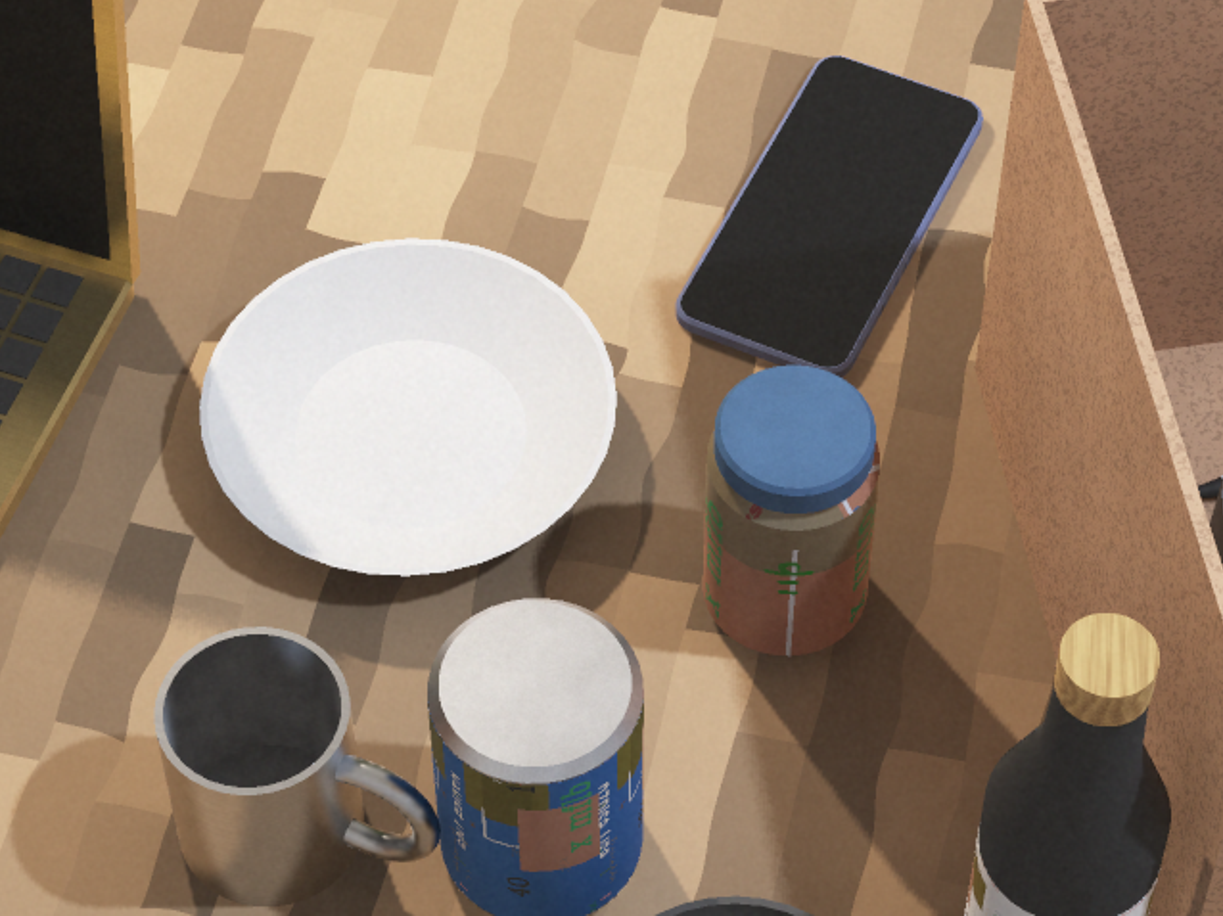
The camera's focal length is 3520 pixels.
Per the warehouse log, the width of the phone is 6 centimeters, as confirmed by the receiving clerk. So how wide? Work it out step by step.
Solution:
True size = 6.0 cm (given)
So the width is 6.0 cm.
